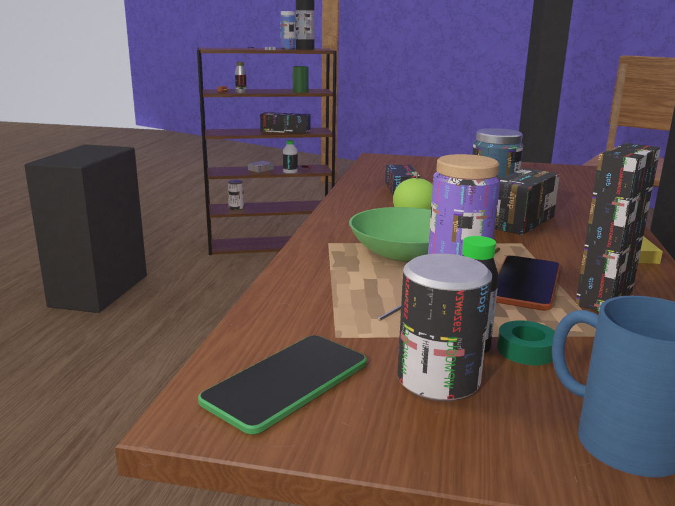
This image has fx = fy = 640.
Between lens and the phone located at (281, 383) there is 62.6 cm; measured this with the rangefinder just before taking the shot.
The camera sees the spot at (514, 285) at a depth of 86.2 cm.
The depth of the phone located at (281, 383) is 62.6 cm.
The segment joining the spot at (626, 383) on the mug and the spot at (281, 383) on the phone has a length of 31 cm.
